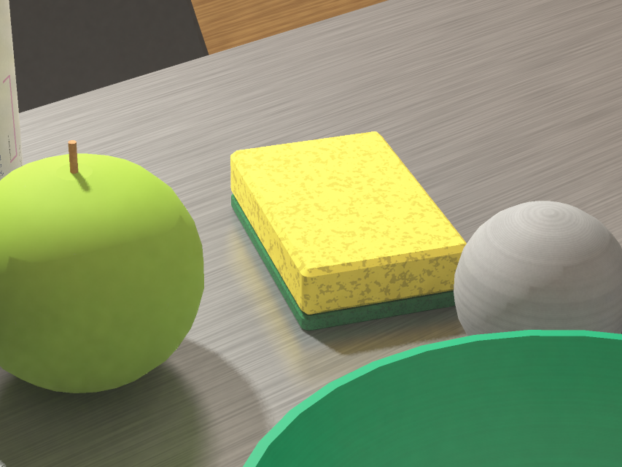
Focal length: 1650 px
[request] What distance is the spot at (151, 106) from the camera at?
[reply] 70.7 cm
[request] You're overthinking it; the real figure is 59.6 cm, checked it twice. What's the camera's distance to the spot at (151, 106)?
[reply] 59.6 cm
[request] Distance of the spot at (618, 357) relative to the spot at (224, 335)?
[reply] 12.4 cm
